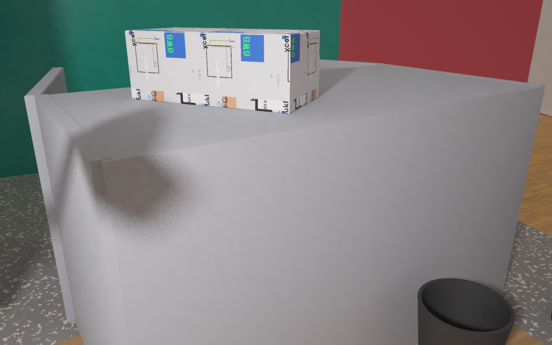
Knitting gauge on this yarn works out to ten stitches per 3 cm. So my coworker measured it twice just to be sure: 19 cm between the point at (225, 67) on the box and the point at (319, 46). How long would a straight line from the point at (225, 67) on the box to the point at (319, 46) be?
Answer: 19 cm
